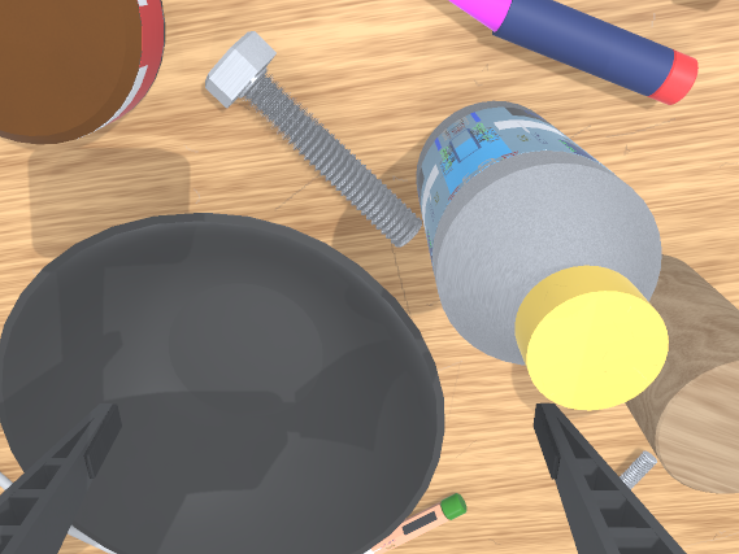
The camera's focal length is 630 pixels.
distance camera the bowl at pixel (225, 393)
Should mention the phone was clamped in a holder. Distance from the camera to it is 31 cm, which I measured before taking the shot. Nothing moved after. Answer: 31 cm.
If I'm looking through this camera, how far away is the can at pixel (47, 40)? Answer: 21.2 cm.
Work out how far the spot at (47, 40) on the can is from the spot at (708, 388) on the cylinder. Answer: 24.8 cm.
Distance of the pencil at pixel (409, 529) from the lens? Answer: 33.8 cm.
